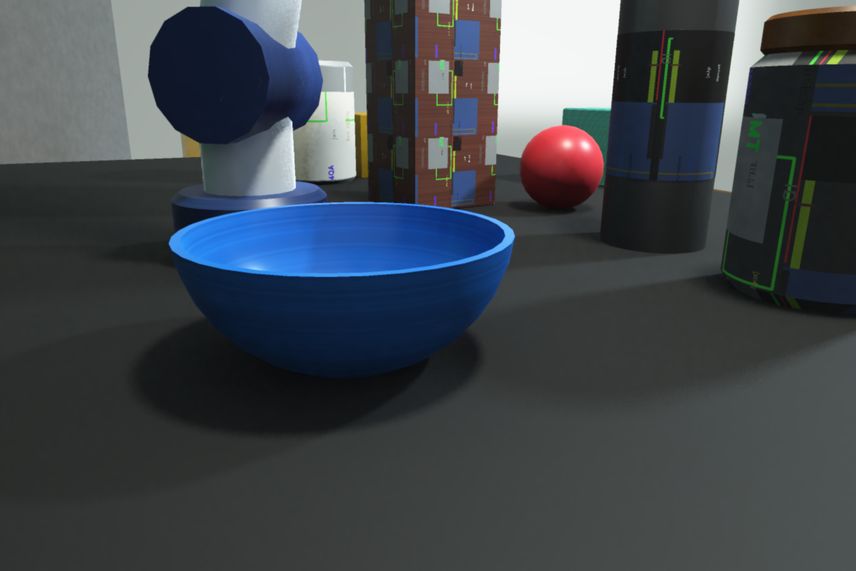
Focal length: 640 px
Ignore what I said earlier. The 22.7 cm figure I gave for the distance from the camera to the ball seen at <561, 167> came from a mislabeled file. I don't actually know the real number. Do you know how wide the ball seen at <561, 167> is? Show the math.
Distance from the camera ~ 45.9 cm
Edges: (531, 197), (591, 137)
Apparent size = sqrt((591 - 531)**2 + (197 - 137)**2) = 85 px
True size = distance from the camera * apparent size / focal length = 45.9 * 85 / 640 = 6.1 cm
